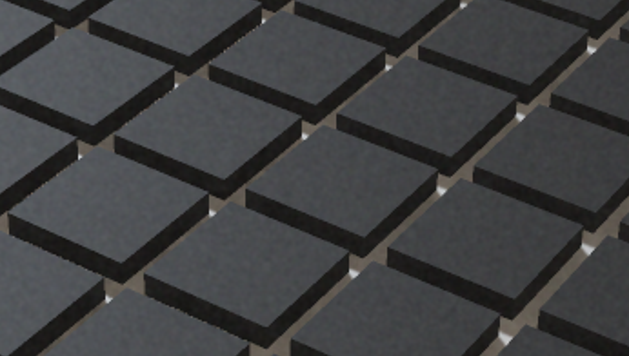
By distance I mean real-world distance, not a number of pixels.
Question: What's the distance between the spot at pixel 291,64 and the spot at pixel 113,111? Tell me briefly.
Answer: Somewhere around 24 millimeters.

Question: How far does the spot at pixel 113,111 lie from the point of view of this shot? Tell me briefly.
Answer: The depth is 243 millimeters.

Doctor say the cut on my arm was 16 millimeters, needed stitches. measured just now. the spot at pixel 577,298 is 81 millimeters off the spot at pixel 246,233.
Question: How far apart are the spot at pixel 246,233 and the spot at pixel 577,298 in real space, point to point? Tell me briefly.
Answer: 81 millimeters, going by the figure you gave.

